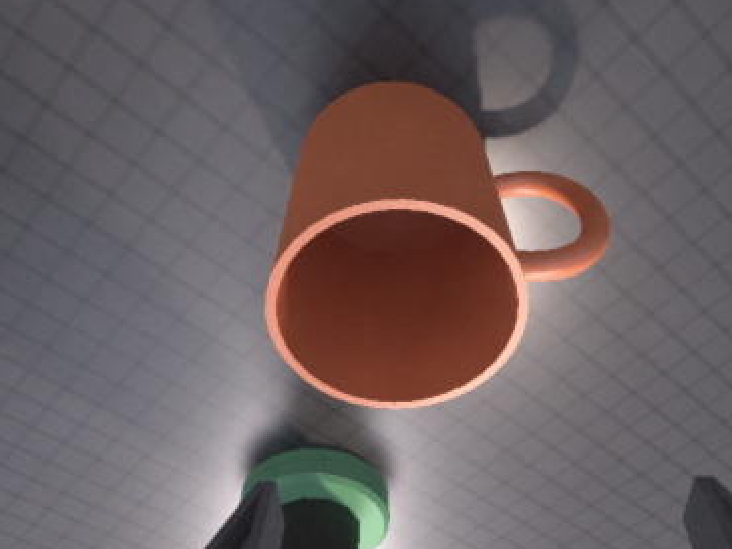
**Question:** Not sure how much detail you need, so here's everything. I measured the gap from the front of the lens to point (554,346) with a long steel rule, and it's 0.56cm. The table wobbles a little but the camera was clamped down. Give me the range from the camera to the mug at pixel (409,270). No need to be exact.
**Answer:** Around 30cm.

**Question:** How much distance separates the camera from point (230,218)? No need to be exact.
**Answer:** Around 31cm.

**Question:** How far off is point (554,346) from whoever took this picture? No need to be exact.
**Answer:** Roughly 35cm. The 0.56cm figure must have the wrong number or unit.

